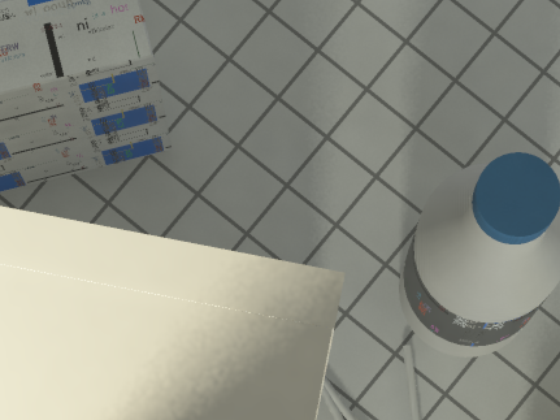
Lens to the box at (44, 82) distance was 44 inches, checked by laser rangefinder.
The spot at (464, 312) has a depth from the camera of 45 inches.
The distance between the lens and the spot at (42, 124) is 47 inches.
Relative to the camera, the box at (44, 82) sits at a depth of 44 inches.
